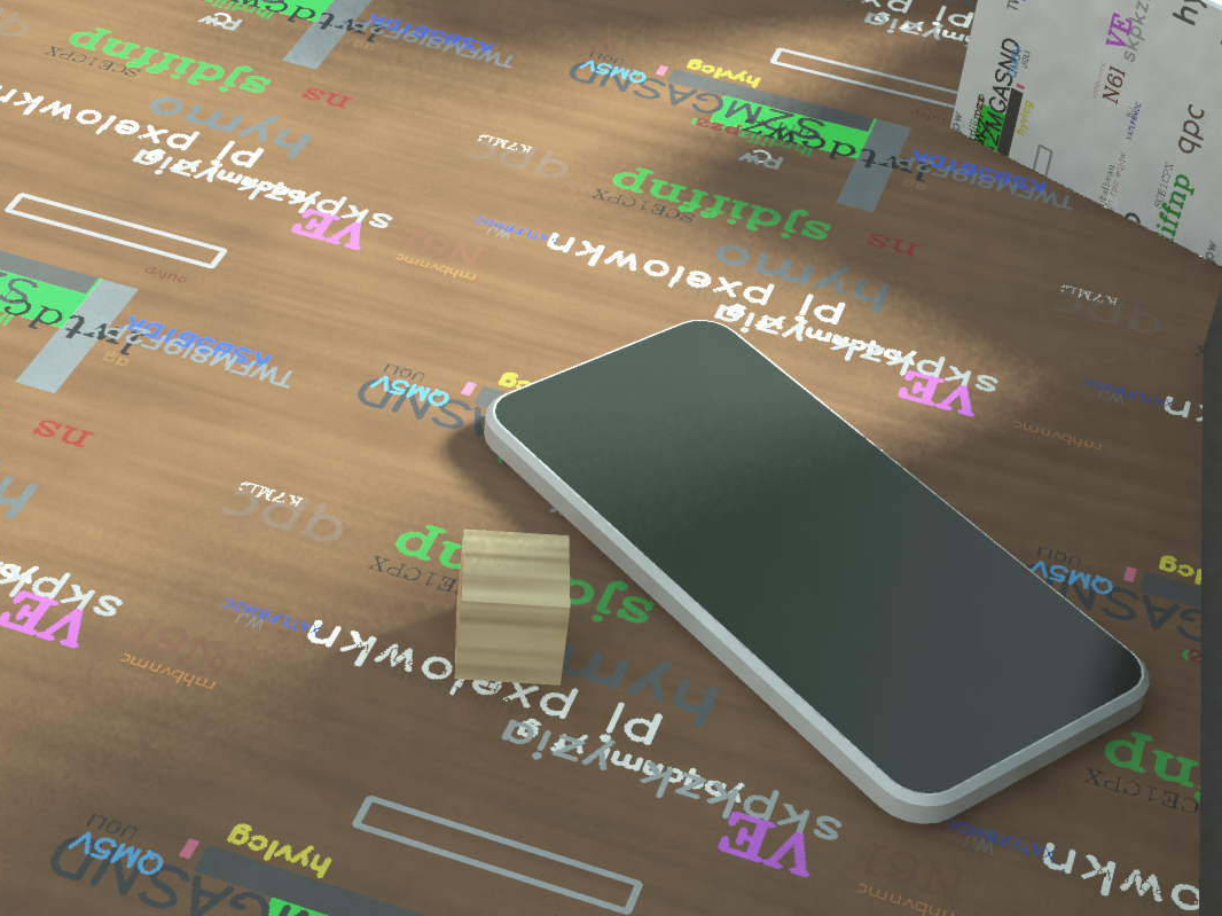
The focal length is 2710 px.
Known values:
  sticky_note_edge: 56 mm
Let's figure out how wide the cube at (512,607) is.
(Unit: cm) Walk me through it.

Depth ≈ 54.3 cm
Edges: (458, 603), (569, 610)
Size in pixels = sqrt((569 - 458)^2 + (610 - 603)^2) = 111 px
Real size = depth * size in pixels / focal length = 54.3 * 111 / 2710 = 2.2 cm
